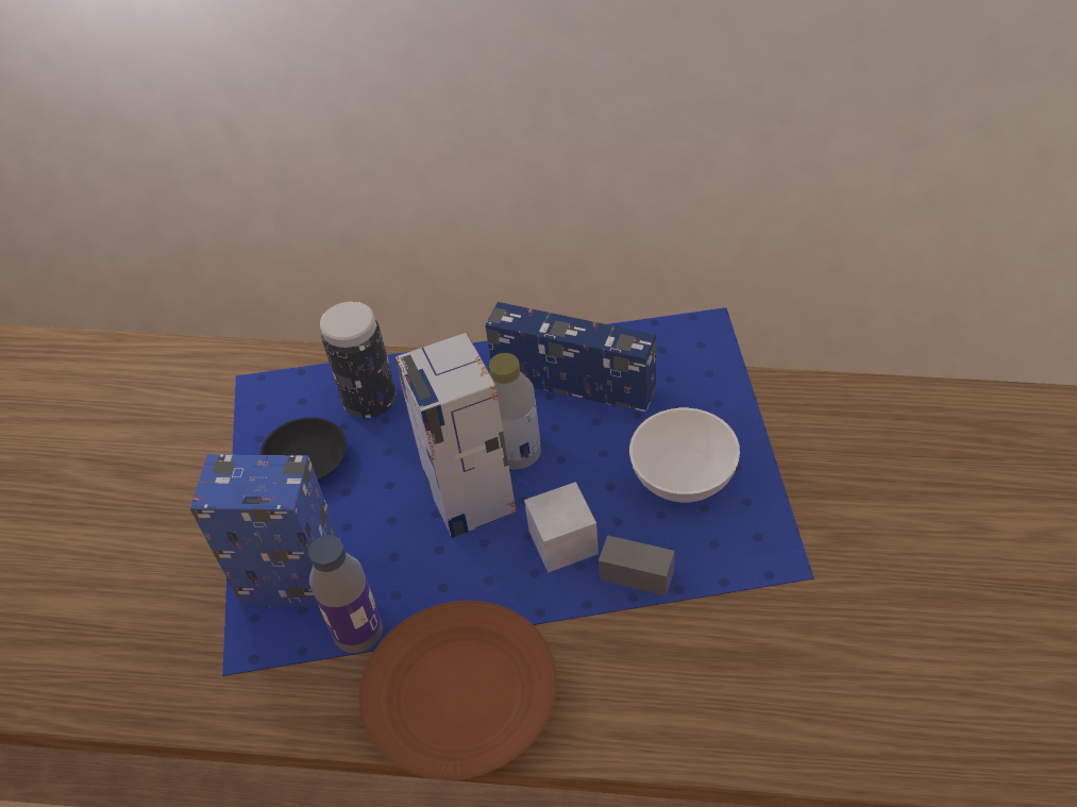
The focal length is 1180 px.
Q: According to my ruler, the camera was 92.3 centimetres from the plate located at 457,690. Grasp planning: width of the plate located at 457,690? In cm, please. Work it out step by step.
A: Distance from the camera ≈ 92.3 cm (given)
Endpoints: (359, 690), (556, 690)
Size in pixels = 556 − 359 = 197 px
Real size = distance from the camera × size in pixels ÷ focal length = 92.3 × 197 ÷ 1180 = 15.4 cm
